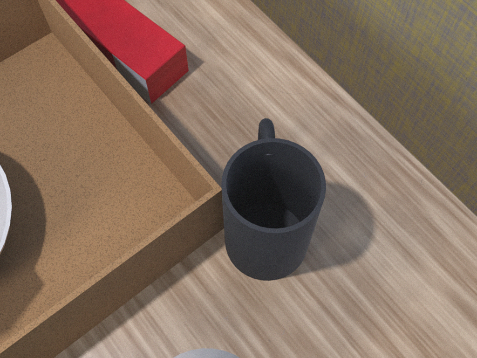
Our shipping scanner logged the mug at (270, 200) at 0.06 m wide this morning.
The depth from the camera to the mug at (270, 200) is 0.44 m.
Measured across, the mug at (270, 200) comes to 0.06 m.
